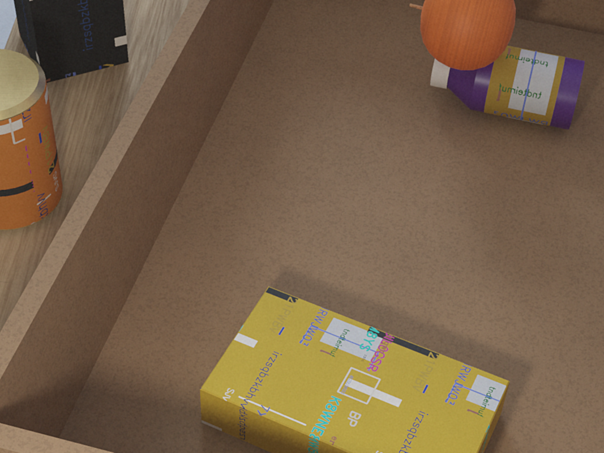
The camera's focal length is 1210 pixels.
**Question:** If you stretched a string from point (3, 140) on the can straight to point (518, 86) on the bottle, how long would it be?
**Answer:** roughly 0.383 m

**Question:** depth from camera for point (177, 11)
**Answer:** roughly 1.037 m

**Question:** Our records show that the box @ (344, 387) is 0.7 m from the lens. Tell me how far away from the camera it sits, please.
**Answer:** 0.7 m

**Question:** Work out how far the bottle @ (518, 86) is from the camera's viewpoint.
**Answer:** roughly 0.881 m

